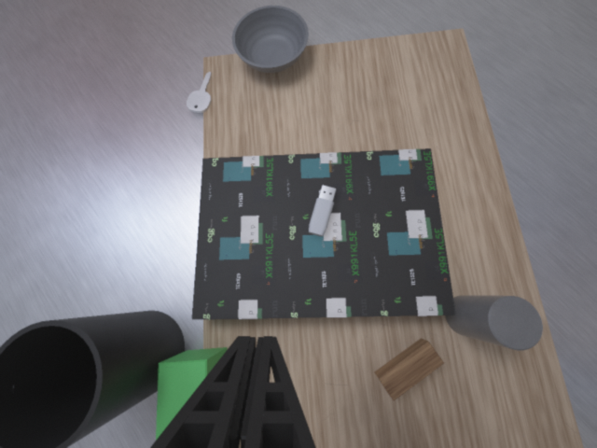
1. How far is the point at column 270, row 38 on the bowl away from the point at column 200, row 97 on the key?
About 10.5 cm
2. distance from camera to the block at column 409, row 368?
About 21.6 cm
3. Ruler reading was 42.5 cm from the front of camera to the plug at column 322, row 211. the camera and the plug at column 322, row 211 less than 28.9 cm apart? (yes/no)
No
